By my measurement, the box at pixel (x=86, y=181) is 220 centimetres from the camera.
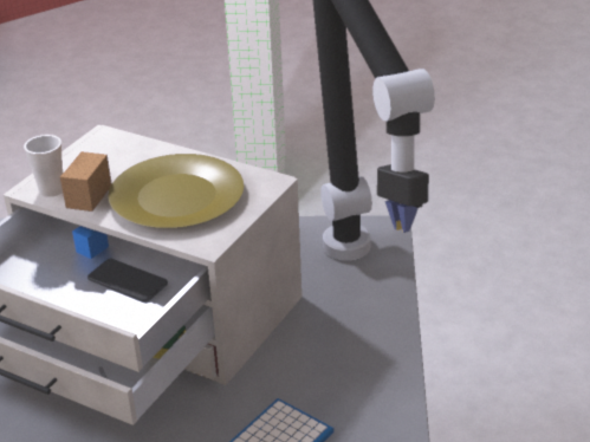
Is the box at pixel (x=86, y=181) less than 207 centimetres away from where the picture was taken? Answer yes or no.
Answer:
No.
